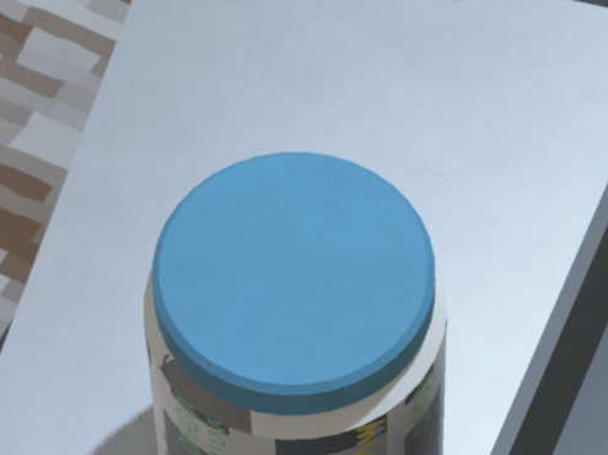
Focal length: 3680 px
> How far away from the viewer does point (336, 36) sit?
approx. 1126 mm
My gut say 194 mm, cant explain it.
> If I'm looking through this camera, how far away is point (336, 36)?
approx. 1126 mm
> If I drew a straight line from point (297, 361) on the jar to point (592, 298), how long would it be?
approx. 111 mm
